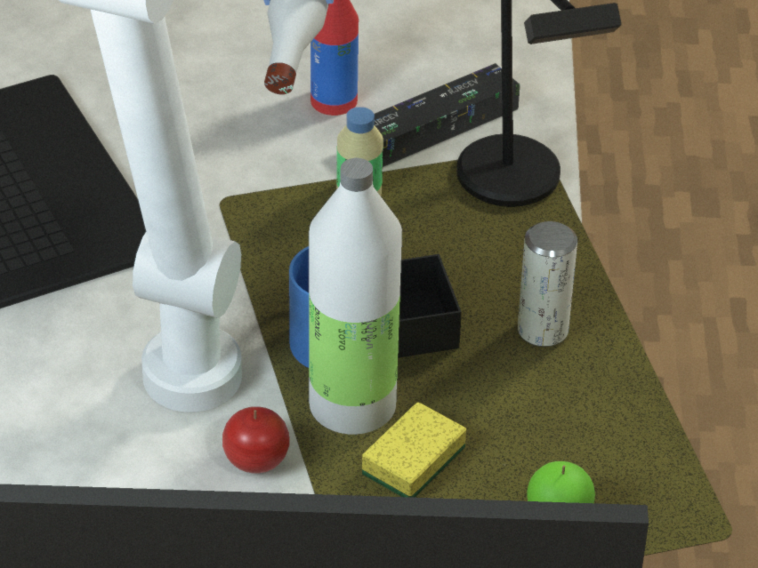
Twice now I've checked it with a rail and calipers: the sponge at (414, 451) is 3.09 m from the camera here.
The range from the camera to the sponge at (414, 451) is 3.09 m.
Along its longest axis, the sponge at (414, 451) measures 0.13 m.
